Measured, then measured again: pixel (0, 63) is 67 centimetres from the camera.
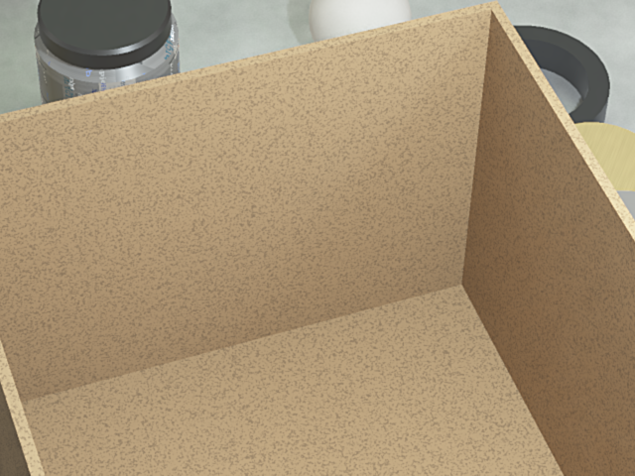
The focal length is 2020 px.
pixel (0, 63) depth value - 67 centimetres
